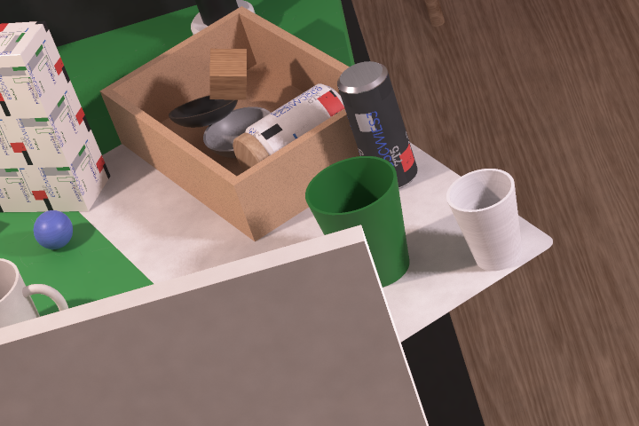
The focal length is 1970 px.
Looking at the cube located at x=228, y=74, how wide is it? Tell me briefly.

I'd put it at 0.04 m.

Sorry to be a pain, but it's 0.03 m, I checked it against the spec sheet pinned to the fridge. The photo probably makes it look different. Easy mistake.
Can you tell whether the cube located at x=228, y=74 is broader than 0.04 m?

No.

